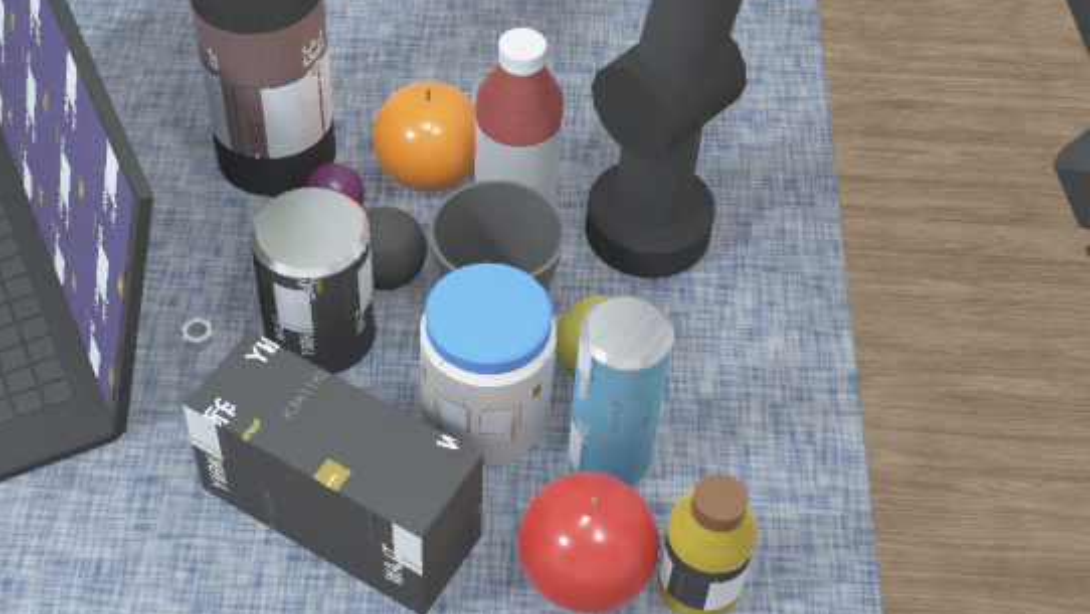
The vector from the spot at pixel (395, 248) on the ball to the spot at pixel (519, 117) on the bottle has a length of 0.119 m.
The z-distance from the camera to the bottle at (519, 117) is 1.025 m.
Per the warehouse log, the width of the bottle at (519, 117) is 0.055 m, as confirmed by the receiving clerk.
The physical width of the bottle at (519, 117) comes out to 0.055 m.
